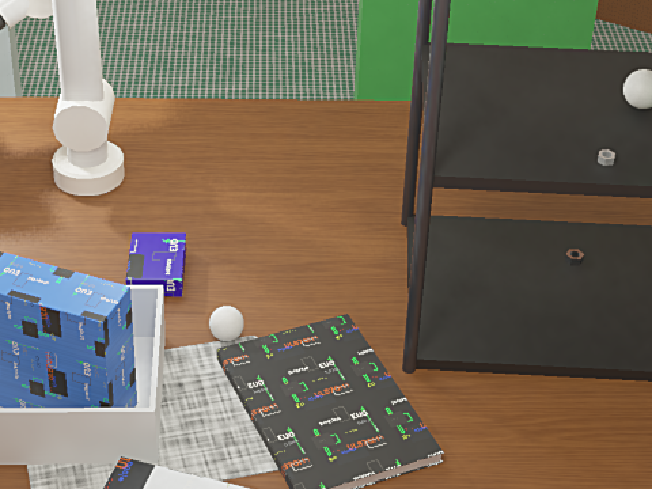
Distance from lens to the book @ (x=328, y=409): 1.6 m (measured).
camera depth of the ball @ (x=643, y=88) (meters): 1.6
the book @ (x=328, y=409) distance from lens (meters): 1.6
